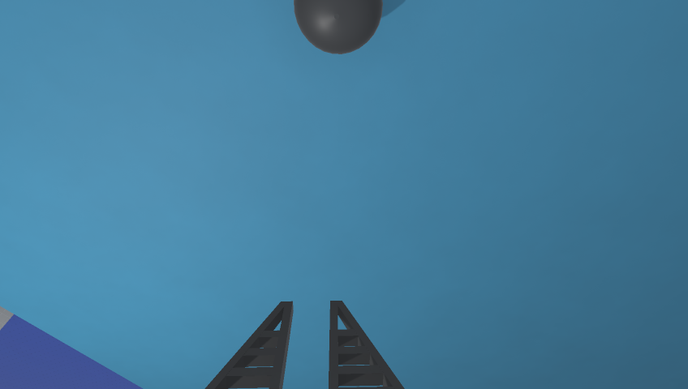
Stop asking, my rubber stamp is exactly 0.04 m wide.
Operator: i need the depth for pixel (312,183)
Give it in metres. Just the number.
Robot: 0.312
